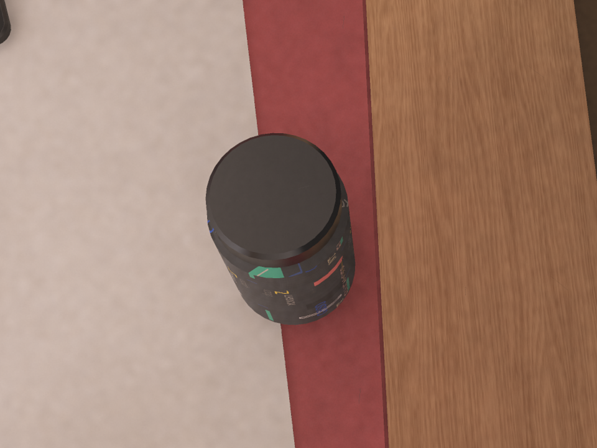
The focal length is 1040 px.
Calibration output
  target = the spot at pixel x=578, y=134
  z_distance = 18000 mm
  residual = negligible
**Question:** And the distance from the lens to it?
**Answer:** That 18000 mm doesn't fit this picture. I'd estimate 1295 mm.

